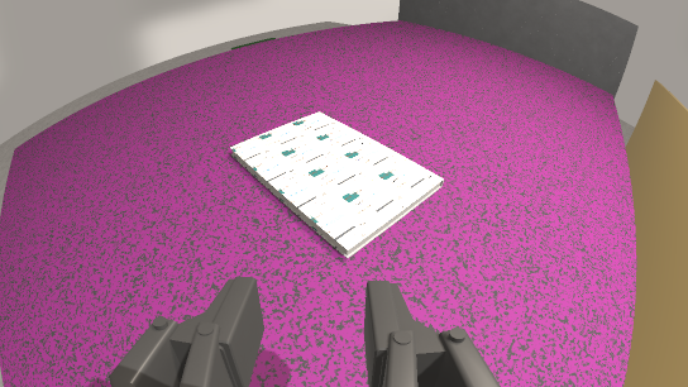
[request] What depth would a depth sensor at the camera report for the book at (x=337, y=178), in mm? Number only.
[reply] 316
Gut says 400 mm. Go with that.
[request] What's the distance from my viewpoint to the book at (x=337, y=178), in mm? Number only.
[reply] 316
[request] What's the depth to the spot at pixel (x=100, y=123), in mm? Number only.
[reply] 461
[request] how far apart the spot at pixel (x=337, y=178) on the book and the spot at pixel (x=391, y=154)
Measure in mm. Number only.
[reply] 78
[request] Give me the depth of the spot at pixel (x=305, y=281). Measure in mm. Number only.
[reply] 234
